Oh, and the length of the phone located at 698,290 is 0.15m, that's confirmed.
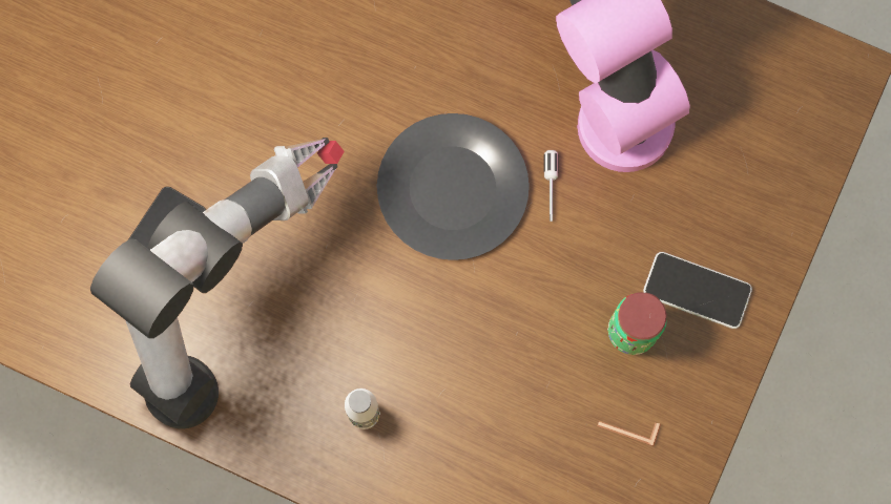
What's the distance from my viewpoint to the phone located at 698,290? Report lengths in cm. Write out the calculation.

True size = 15.0 cm, as given
Opposite edges: (649, 272), (745, 307)
Size in the image = √((745 - 649)² + (307 - 272)²) = 102 px
Focal length ≈ 1600 px
Depth = focal length × true size / size in the image = 1600 × 15.0 / 102 = 235.3 cm
